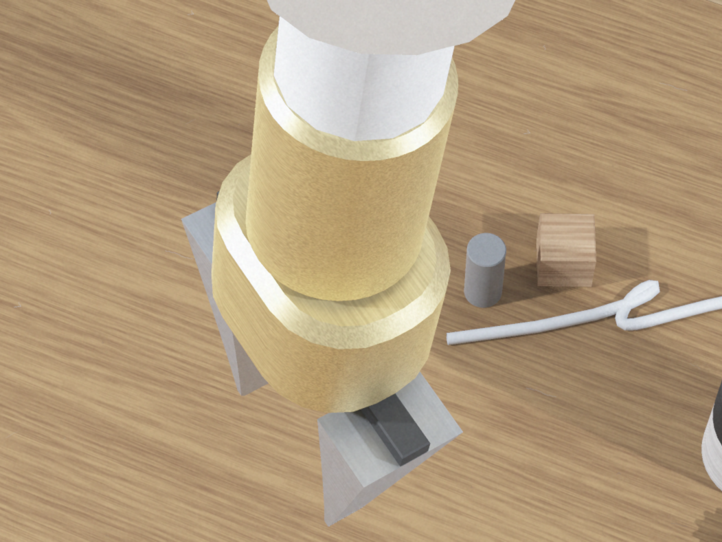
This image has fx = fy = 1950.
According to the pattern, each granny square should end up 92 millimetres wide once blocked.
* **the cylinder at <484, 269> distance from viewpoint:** 1017 millimetres
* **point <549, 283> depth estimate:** 1056 millimetres
